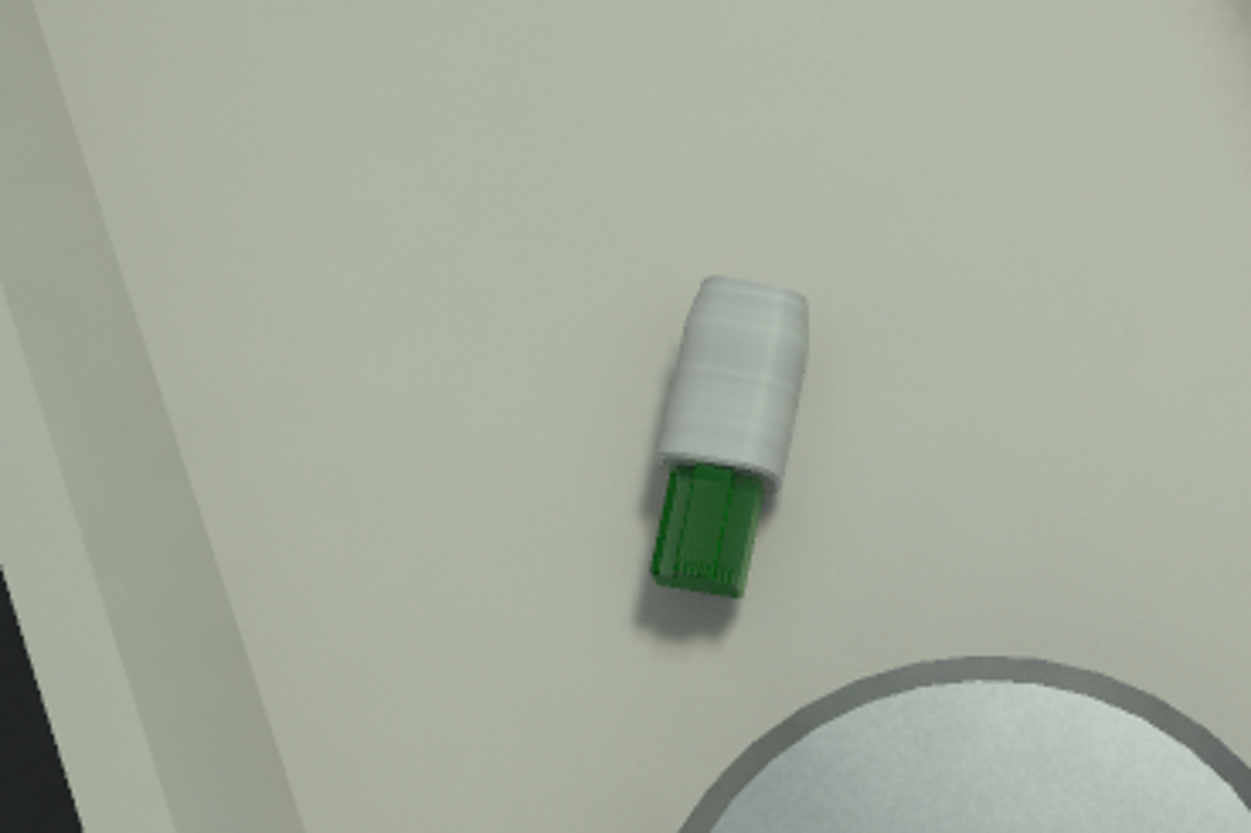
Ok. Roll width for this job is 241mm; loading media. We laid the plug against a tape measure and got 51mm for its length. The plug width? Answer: 20mm wide.
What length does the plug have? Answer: It's 51mm.
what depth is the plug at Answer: The depth is 473mm.
